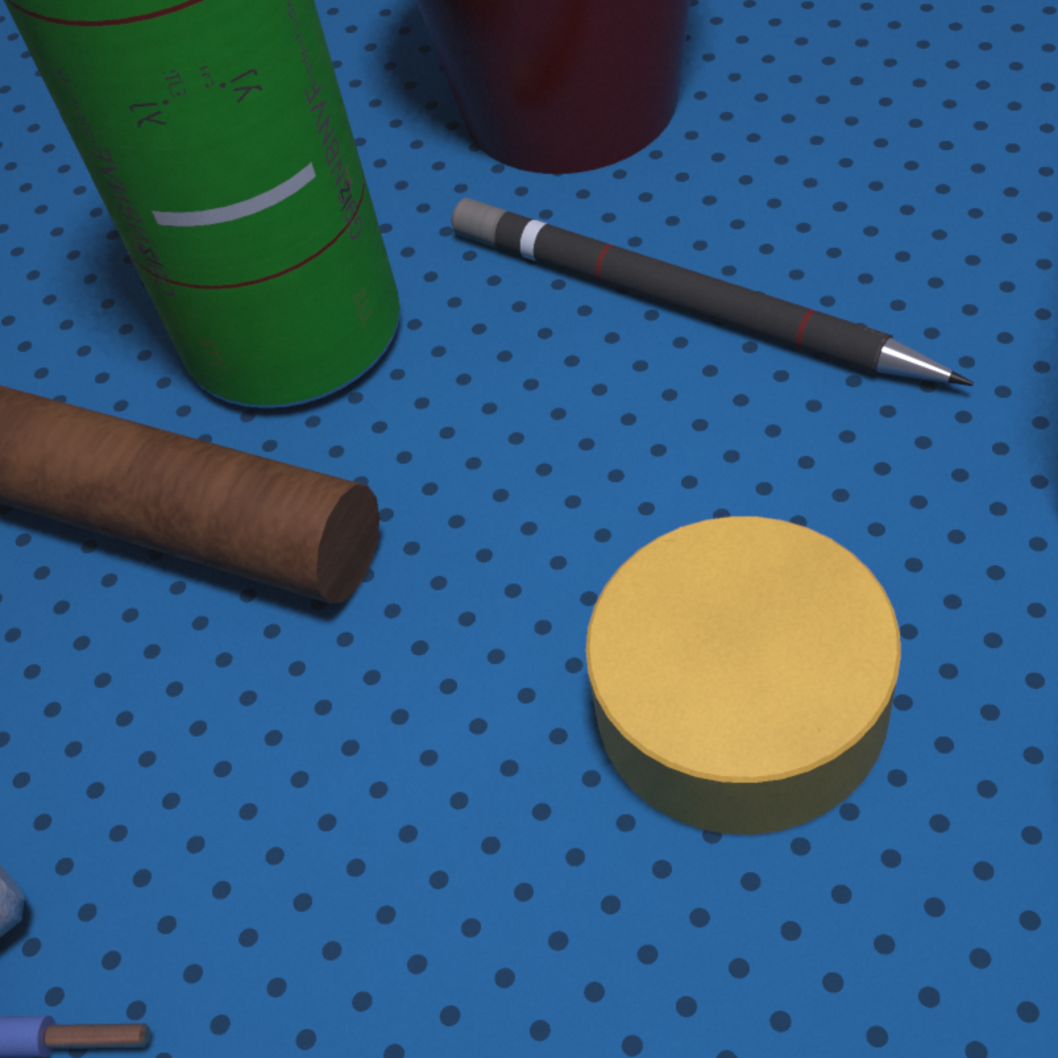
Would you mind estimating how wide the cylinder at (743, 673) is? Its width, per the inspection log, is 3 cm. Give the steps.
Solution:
Real size = 3.0 cm (from the question)
There's nothing to calculate: the width is 3.0 cm.
